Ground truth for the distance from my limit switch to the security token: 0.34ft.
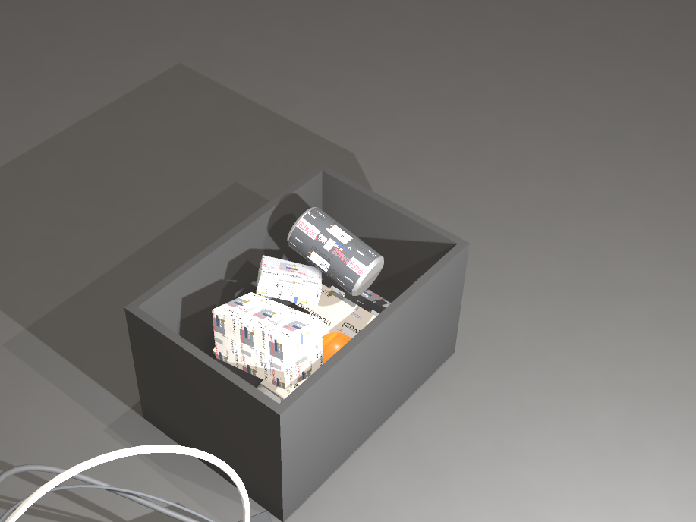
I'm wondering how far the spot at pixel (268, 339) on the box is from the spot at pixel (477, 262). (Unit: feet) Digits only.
1.8
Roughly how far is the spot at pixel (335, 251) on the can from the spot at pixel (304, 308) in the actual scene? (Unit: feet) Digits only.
0.4
